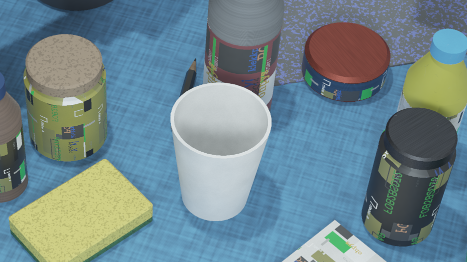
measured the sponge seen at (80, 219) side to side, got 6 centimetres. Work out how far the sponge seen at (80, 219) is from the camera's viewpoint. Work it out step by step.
Physical size = 6.0 cm (your figure)
Endpoints: (60, 185), (103, 252)
Size in pixels = √((103 − 60)² + (252 − 185)²) = 80 px
Focal length ≈ 1180 px
Depth = focal length × physical size ÷ size in pixels = 1180 × 6.0 ÷ 80 = 88.5 cm
